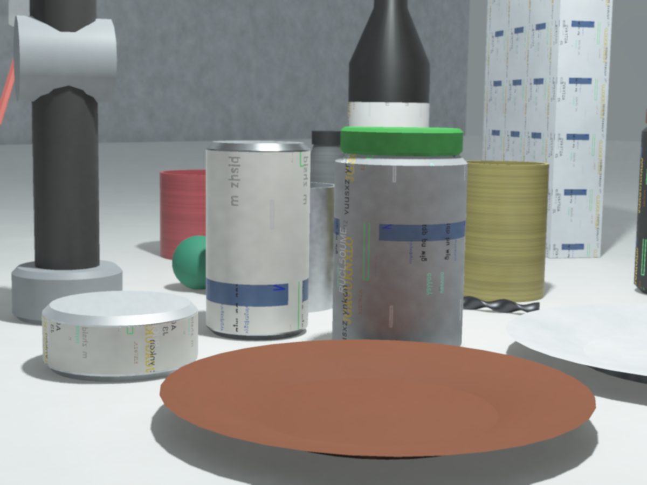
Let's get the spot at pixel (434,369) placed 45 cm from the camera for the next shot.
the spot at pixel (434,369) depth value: 55.1 cm
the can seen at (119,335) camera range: 54.4 cm
